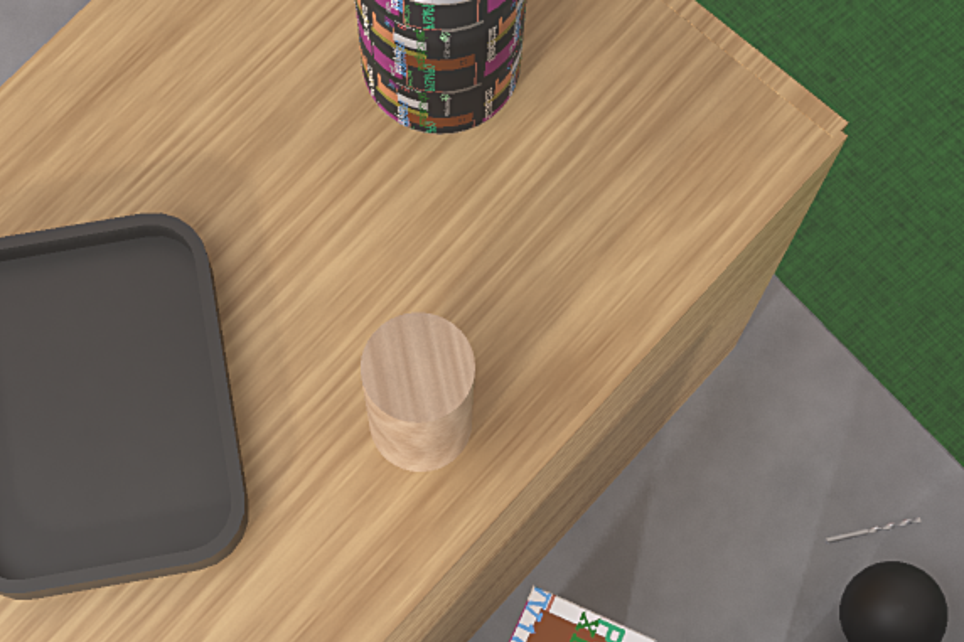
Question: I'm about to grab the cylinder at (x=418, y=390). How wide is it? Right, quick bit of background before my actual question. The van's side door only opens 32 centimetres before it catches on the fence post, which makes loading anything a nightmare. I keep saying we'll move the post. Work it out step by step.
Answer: Depth ≈ 63.8 cm
Edges: (364, 391), (472, 391)
Size in the image = 472 - 364 = 108 px
Focal length ≈ 1810 px
Physical size = depth × size in the image / focal length = 63.8 × 108 / 1810 = 3.8 cm
